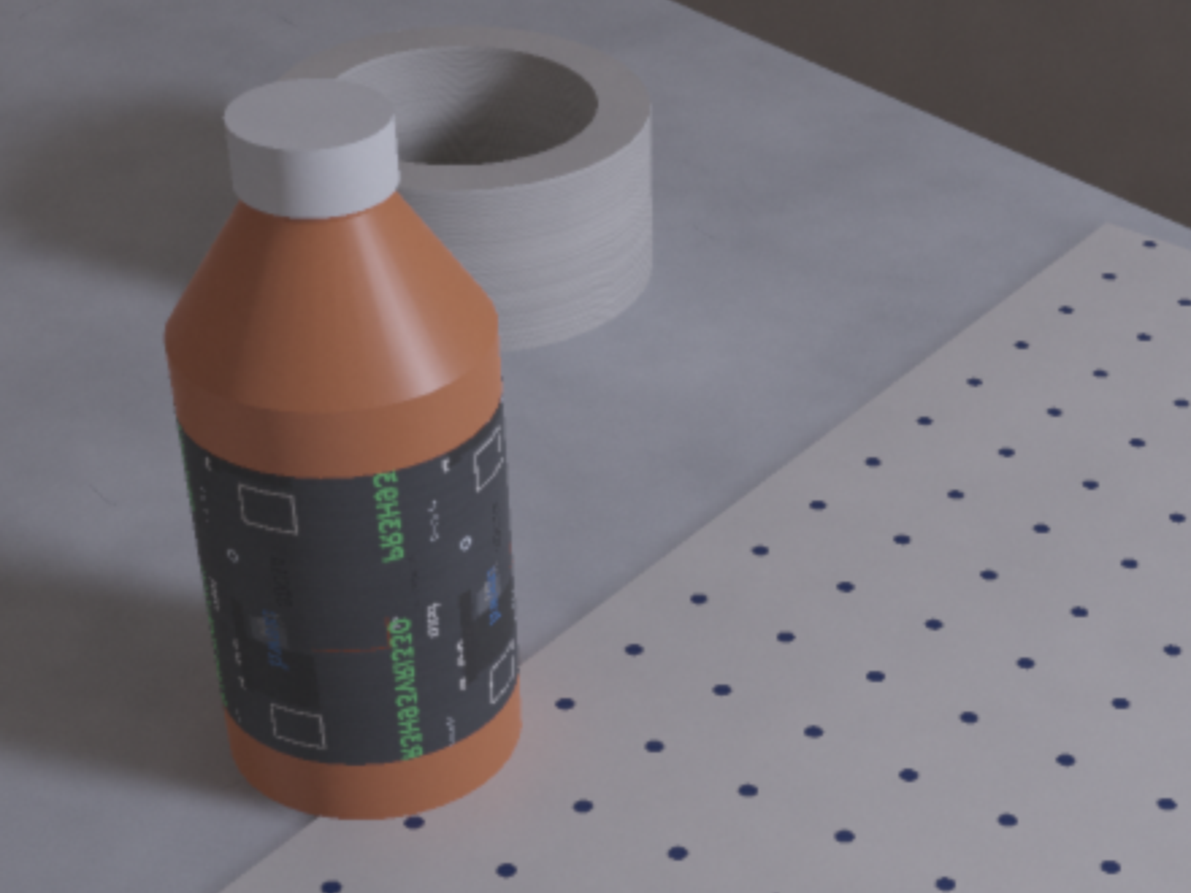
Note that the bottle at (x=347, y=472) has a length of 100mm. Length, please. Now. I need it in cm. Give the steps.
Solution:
Actual size ≈ 10.0 cm (your figure)
So the length is 10.0 cm.
